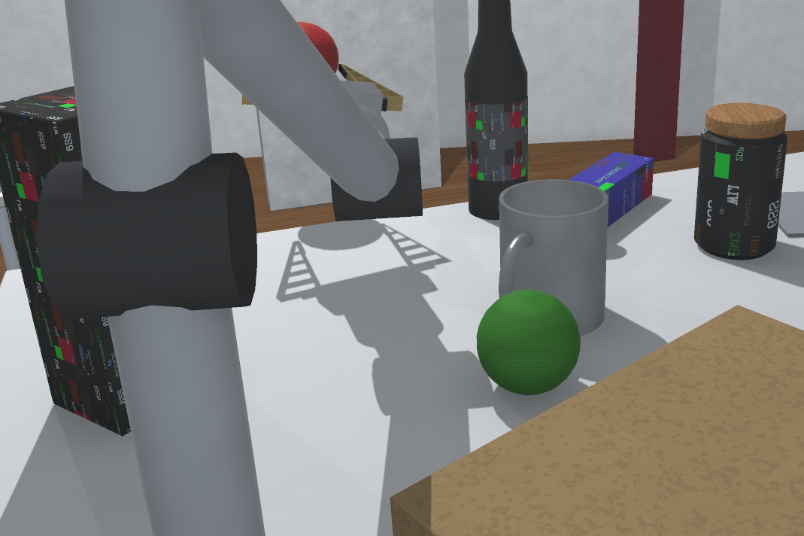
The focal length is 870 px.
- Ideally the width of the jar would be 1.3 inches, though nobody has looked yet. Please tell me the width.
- 2.7 inches
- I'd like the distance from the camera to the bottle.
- 31.5 inches
